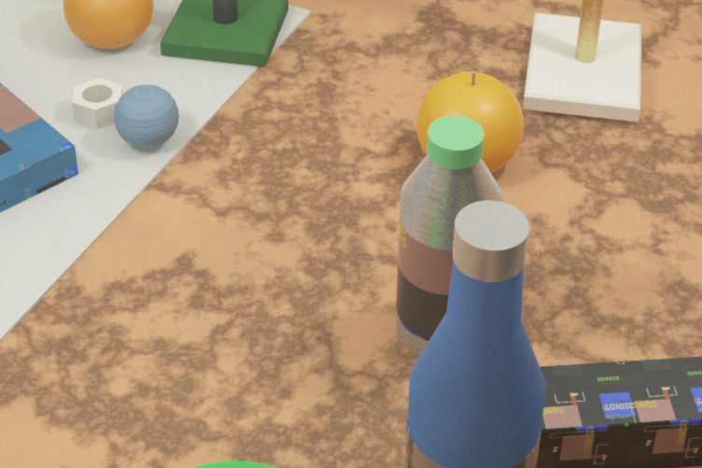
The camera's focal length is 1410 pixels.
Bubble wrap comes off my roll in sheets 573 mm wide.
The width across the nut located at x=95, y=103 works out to 31 mm.
